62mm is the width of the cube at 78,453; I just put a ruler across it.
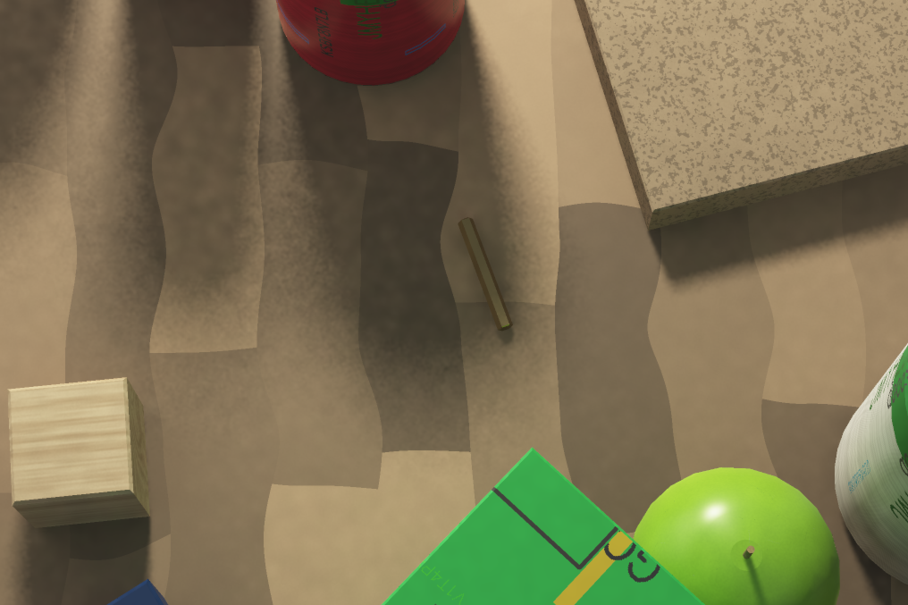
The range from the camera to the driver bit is 972mm.
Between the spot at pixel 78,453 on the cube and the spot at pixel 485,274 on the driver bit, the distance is 215mm.
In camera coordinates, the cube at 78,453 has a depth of 896mm.
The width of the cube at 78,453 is 62mm.
